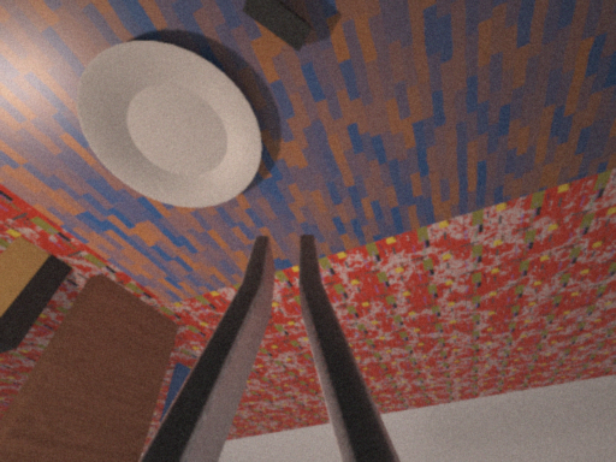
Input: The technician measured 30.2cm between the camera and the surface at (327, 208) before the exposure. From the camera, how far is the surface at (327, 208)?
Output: 30.2cm
